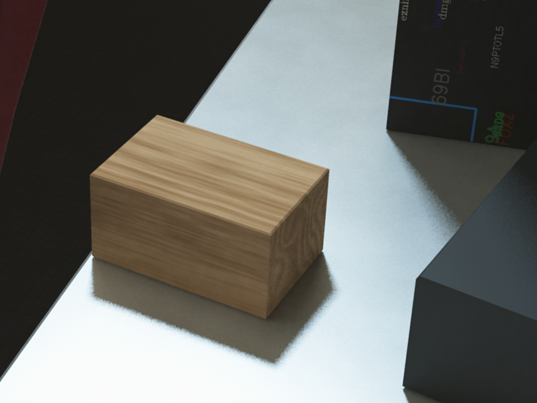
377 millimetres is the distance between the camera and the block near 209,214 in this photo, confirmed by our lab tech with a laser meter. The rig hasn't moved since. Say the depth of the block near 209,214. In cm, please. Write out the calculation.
Depth = 37.7 cm (your figure)
No estimate is needed, so the answer is 37.7 cm.
